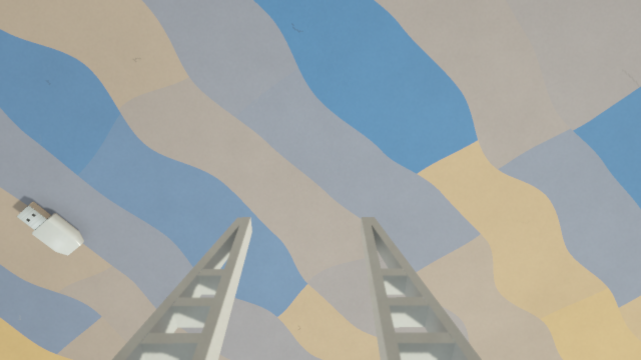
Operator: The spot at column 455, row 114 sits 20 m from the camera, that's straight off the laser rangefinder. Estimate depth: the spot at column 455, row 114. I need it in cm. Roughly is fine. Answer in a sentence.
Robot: That 20 m doesn't fit this picture. I'd estimate 20 centimetres.
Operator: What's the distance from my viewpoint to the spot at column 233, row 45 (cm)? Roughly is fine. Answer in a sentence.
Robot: It's about 18 centimetres away.
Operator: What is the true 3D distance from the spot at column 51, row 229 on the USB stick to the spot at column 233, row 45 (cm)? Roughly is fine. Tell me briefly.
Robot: Just about 15 centimetres.
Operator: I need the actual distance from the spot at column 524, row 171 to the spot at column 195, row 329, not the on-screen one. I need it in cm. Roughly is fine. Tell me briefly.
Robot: Around 23 centimetres, point to point.
